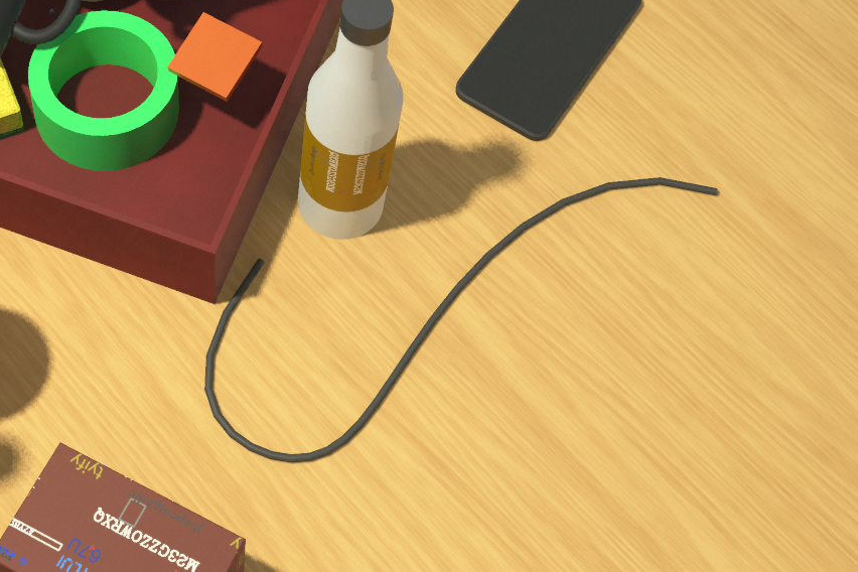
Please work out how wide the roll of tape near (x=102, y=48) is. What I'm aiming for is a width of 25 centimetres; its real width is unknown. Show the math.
Distance from the camera ≈ 112.2 cm
Edges: (32, 101), (177, 80)
Size in pixels = √((177 − 32)² + (101 − 80)²) = 147 px
Focal length ≈ 1630 px
Real size = distance from the camera × size in pixels / focal length = 112.2 × 147 / 1630 = 10.1 cm
